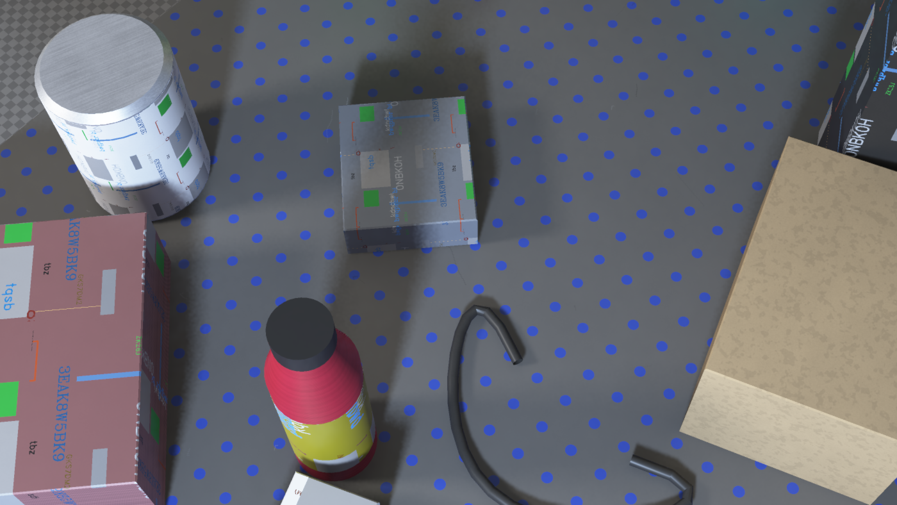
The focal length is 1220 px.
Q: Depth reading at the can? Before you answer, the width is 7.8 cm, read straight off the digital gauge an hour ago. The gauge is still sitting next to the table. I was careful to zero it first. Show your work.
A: Physical size = 7.8 cm (as stated)
Edges: (68, 149), (184, 85)
Apparent size = sqrt((184 - 68)**2 + (149 - 85)**2) = 132 px
Distance = focal length * physical size / apparent size = 1220 * 7.8 / 132 = 72.1 cm
